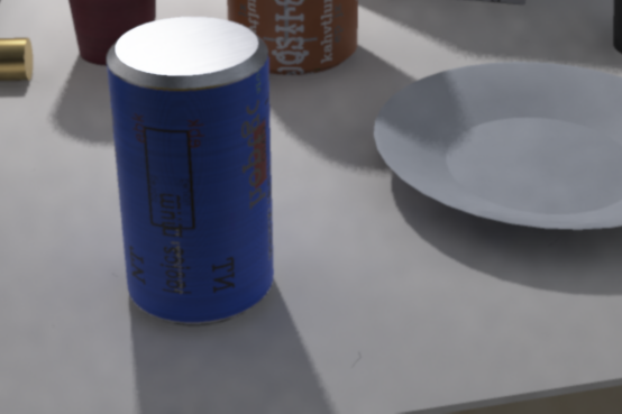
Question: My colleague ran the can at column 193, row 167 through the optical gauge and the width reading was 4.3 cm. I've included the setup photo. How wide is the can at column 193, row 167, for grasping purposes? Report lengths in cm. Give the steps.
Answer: Real span = 4.3 cm (as stated)
There's nothing to calculate: the width is 4.3 cm.
